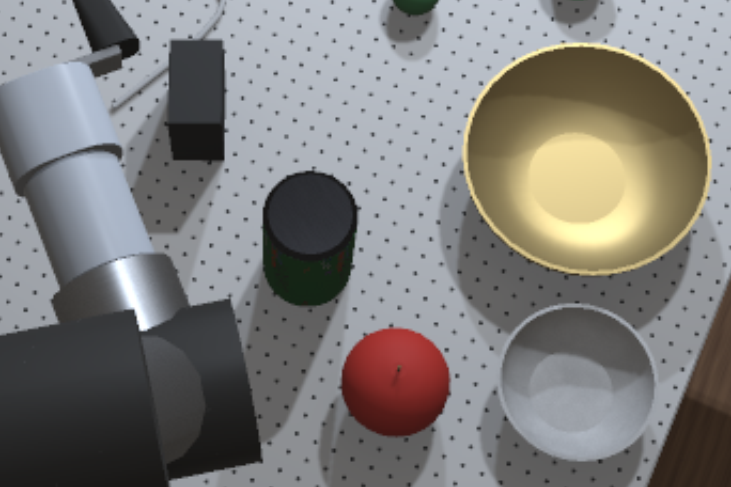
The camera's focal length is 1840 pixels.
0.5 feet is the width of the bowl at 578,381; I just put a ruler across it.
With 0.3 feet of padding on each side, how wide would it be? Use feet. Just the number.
1.1
